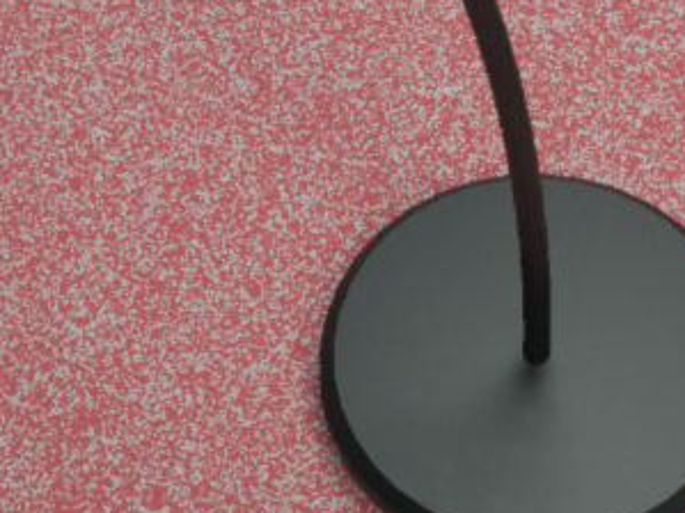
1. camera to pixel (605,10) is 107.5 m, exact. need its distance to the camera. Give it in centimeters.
It looks closer to 107.5cm, so I'd double-check that 107.5 m.
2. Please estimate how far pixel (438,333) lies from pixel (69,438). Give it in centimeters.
12.2cm
